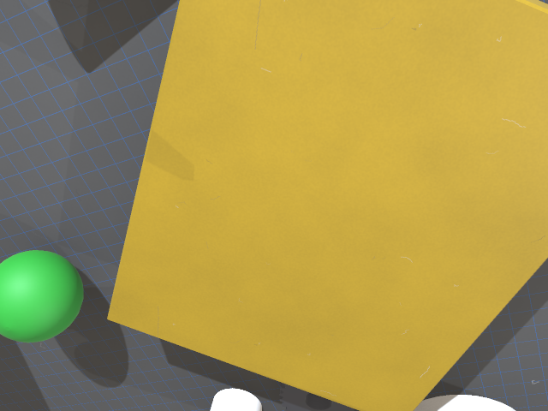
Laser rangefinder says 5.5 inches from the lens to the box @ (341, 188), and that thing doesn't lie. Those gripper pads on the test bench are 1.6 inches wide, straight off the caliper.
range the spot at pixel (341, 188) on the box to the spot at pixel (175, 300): 2.9 inches
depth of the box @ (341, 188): 5.5 inches
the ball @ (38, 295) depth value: 7.1 inches
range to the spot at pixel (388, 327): 6.5 inches
